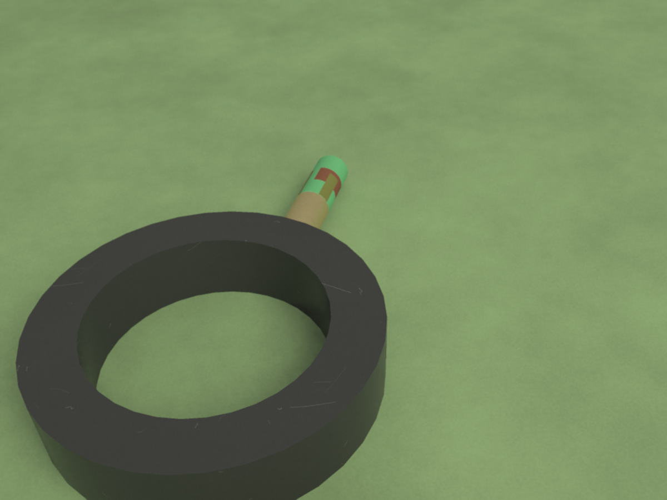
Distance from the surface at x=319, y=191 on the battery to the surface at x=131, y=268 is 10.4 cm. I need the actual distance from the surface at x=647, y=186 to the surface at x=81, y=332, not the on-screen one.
~29.3 cm
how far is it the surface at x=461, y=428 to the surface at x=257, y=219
~12.6 cm
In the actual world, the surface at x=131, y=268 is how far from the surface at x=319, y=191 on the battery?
10.4 cm
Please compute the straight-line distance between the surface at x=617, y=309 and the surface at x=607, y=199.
~8.5 cm
